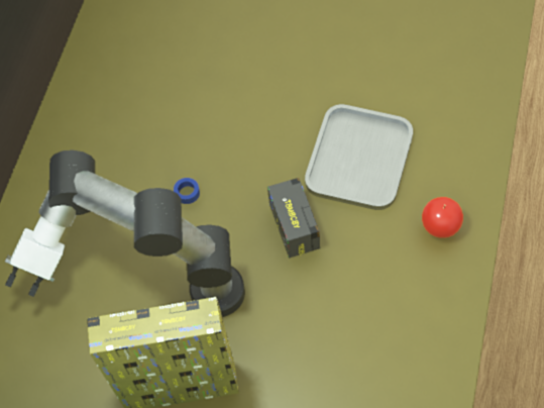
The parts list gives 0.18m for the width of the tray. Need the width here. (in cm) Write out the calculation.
Real size = 18.0 cm (given)
There's nothing to calculate: the width is 18.0 cm.
